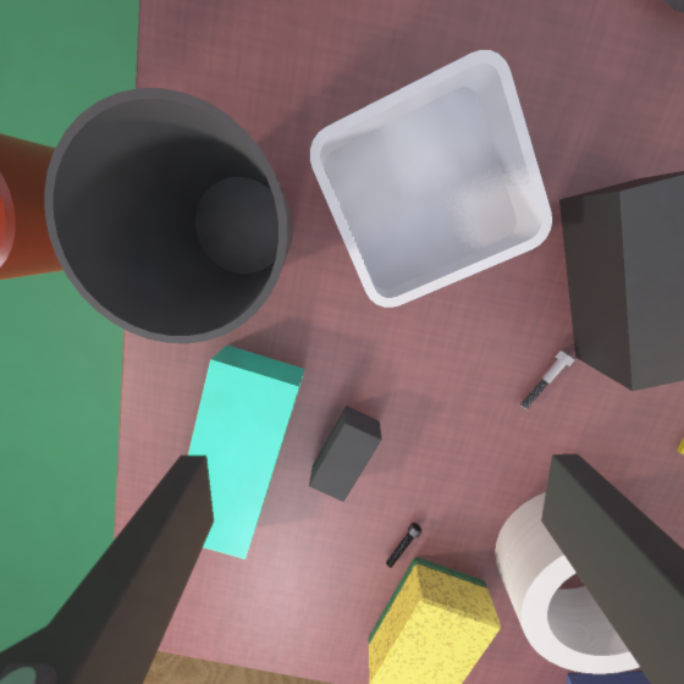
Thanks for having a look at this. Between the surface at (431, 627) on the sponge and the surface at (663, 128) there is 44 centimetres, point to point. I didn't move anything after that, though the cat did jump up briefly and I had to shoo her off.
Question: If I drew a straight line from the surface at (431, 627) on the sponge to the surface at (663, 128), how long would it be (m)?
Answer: 0.44

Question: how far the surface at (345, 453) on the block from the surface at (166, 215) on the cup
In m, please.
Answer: 0.224

